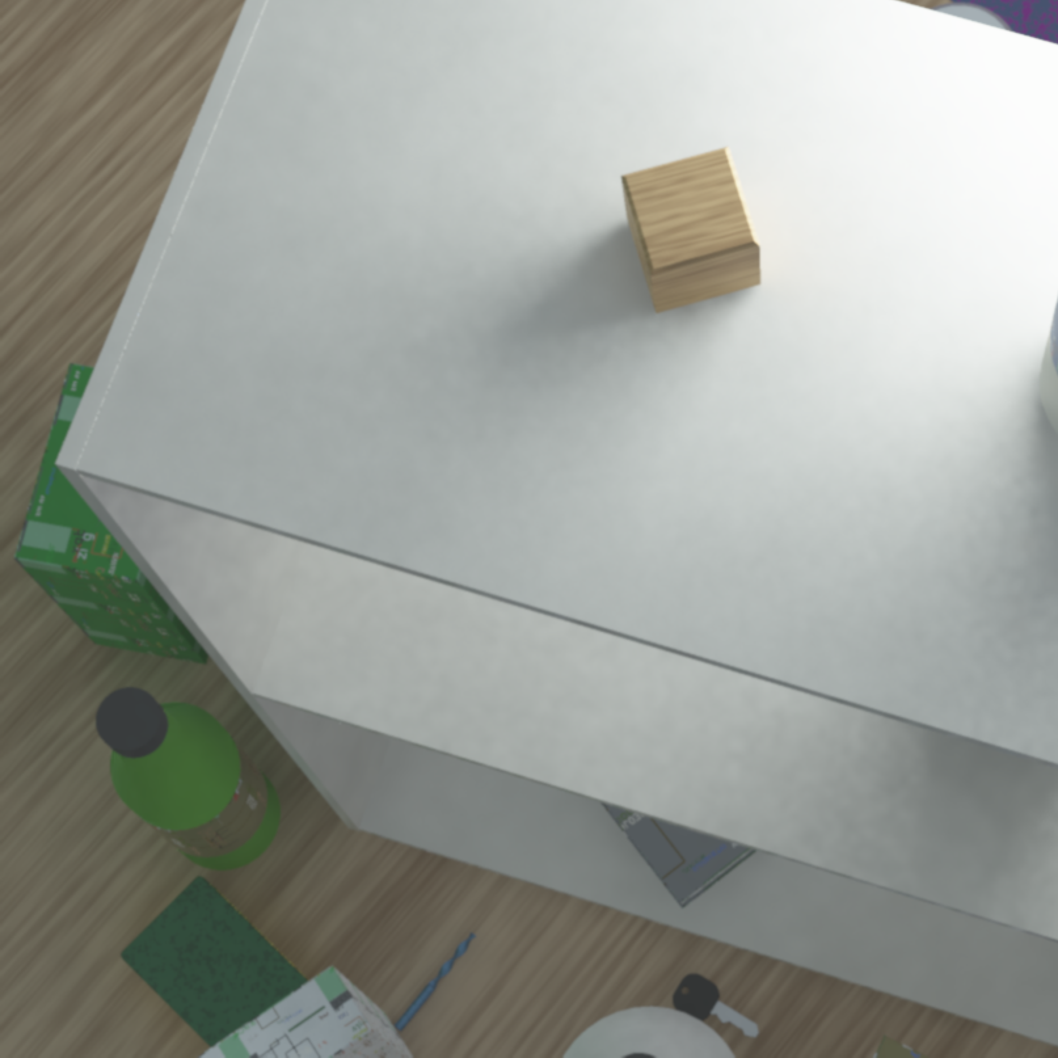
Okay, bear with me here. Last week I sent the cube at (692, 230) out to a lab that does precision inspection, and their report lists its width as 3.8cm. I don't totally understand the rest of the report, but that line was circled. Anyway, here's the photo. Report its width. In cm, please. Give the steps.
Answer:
Physical size = 3.8 cm (given)
No estimate is needed, so the answer is 3.8 cm.
